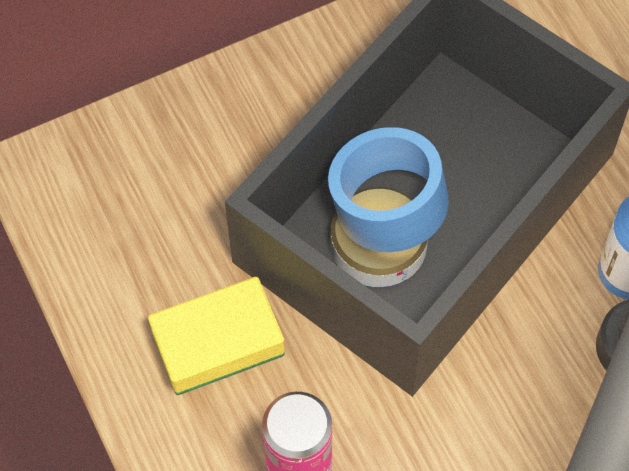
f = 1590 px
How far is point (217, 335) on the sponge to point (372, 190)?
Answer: 19 cm
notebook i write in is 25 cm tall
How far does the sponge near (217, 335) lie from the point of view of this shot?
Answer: 133.6 cm
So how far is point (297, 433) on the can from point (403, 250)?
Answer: 23.6 cm
